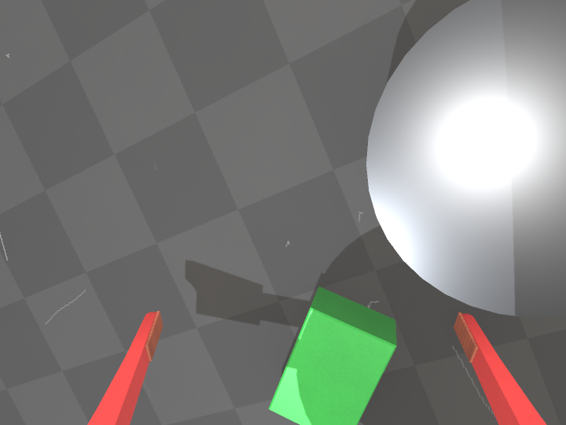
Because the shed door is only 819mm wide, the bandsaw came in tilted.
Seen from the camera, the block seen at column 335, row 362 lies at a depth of 137mm.
